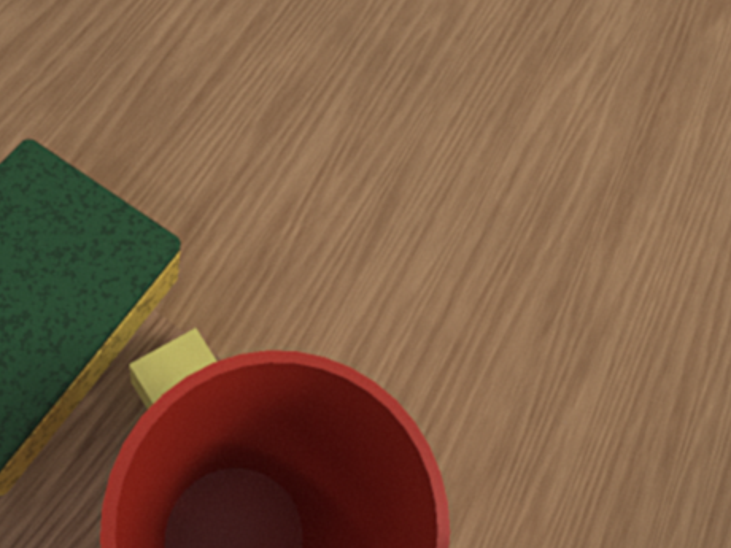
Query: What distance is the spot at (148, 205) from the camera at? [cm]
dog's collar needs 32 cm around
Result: I'd estimate 29.2 cm.
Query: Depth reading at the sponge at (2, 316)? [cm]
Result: Estimated at 22.7 cm.
